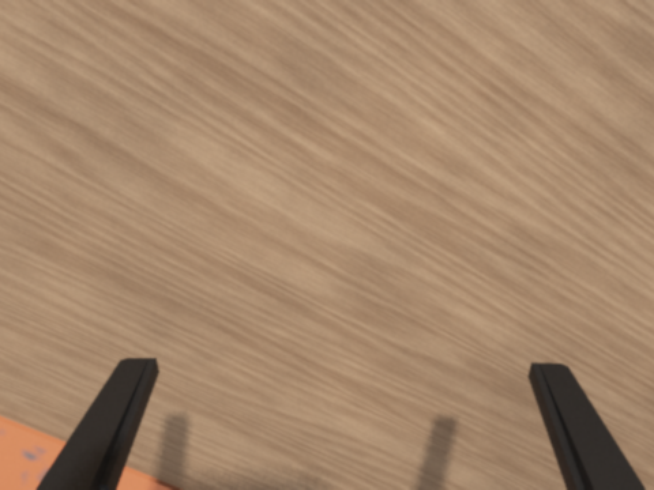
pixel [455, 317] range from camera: 17.9 cm
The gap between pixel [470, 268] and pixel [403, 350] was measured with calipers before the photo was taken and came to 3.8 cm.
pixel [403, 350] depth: 20.5 cm
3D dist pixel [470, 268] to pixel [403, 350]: 3.8 cm
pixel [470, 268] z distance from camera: 18.7 cm
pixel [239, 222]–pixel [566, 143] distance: 9.5 cm
